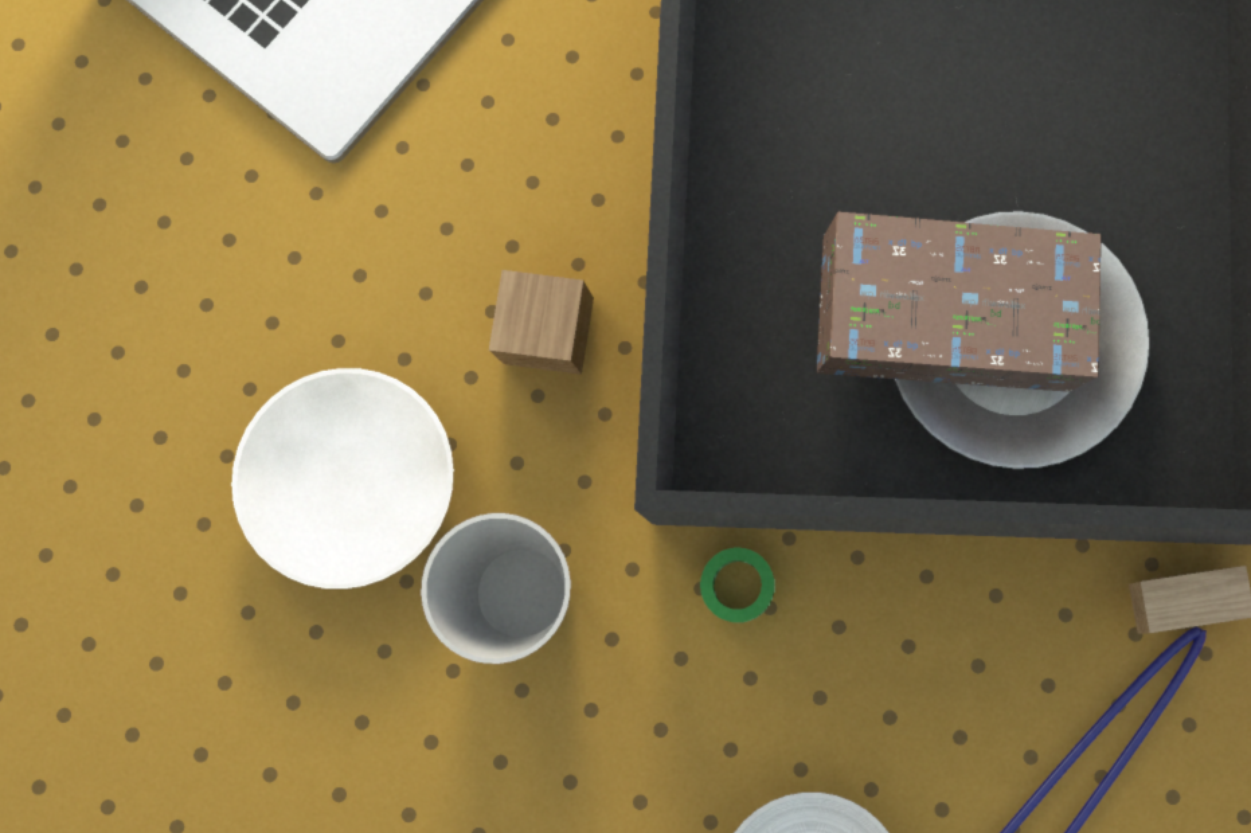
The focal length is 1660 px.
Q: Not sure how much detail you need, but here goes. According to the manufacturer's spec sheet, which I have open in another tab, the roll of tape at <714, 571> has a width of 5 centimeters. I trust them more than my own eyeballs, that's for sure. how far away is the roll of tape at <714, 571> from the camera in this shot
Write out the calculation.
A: Real span = 5.0 cm, as given
Endpoints: (700, 585), (774, 585)
Span in pixels = 774 - 700 = 74 px
Depth = focal length × real span / span in pixels = 1660 × 5.0 / 74 = 112.2 cm
